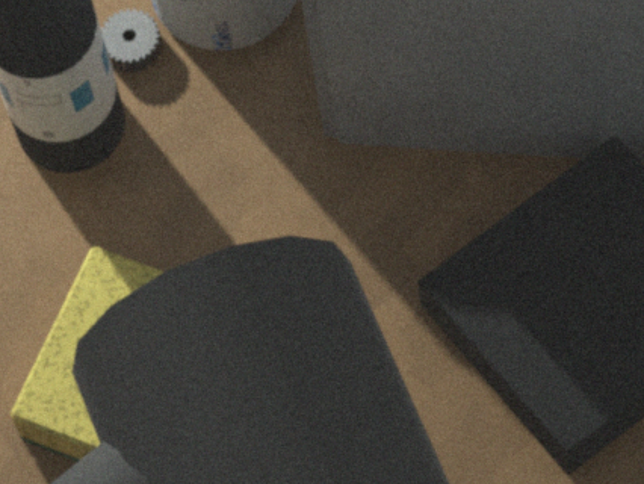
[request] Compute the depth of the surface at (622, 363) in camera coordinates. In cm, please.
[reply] 168.7 centimetres.
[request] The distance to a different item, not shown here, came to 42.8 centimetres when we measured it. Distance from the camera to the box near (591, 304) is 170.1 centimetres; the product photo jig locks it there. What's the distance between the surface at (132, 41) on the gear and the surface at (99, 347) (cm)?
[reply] 70 centimetres.
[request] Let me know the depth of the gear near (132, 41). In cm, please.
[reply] 180.5 centimetres.
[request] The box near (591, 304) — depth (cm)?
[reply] 170.1 centimetres.
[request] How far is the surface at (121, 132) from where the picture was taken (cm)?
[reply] 179.5 centimetres.
